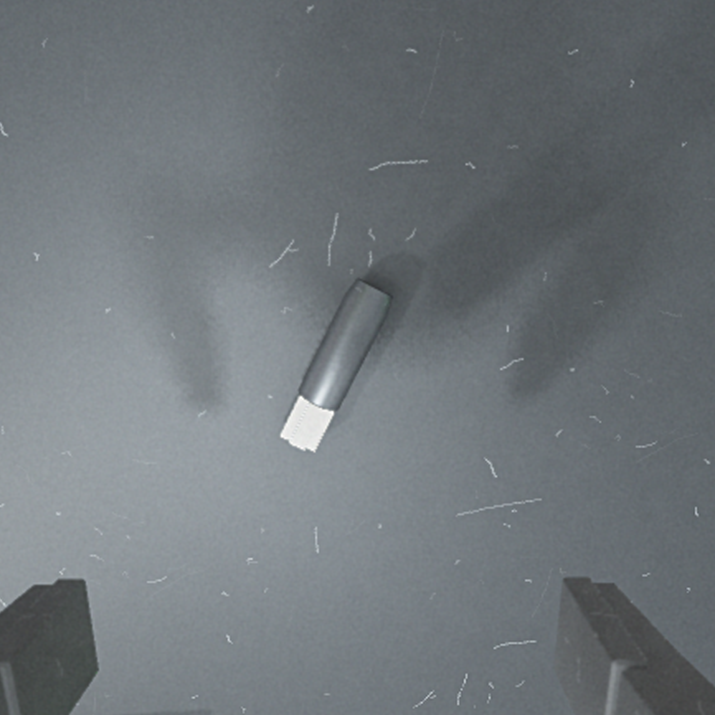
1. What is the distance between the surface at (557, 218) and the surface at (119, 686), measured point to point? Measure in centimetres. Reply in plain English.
About 22.7 centimeters.
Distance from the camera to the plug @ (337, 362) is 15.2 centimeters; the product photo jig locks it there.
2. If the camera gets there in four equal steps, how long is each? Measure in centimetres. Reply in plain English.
That comes to 3.8 centimeters.
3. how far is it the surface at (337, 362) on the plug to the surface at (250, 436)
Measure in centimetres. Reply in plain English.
Straight line: 4.3 centimeters.
